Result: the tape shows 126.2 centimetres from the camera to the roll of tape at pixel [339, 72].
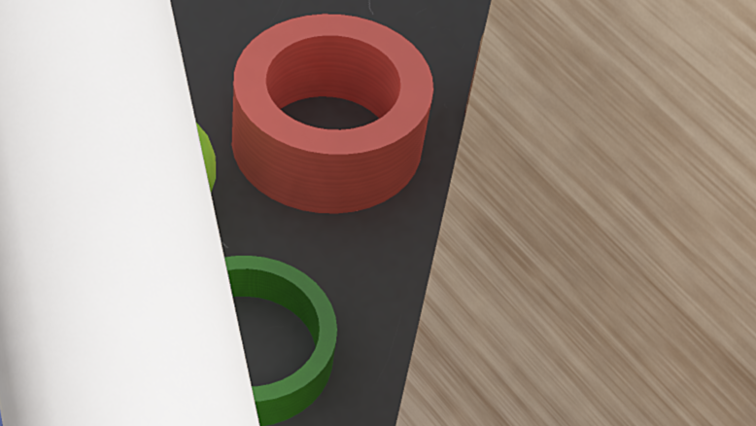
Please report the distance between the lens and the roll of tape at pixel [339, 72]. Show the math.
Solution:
Distance ≈ 126.2 cm, as given
So the depth is 126.2 cm.
